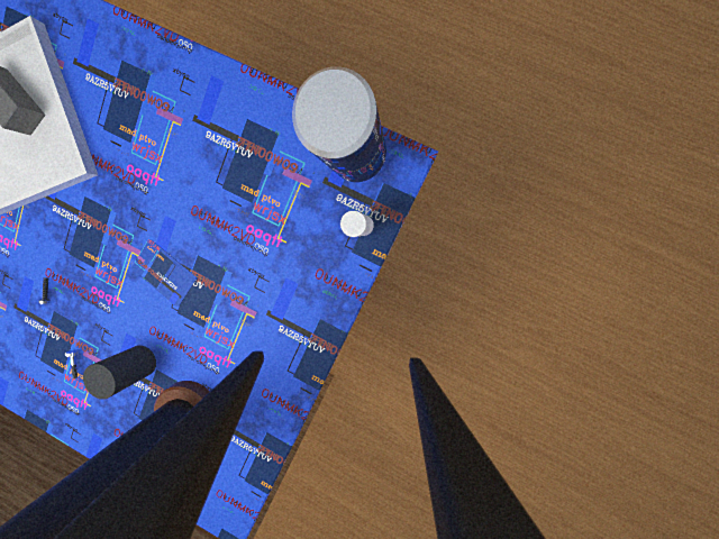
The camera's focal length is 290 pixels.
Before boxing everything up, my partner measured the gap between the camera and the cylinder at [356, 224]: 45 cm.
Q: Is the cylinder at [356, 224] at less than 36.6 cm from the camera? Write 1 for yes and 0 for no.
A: 0
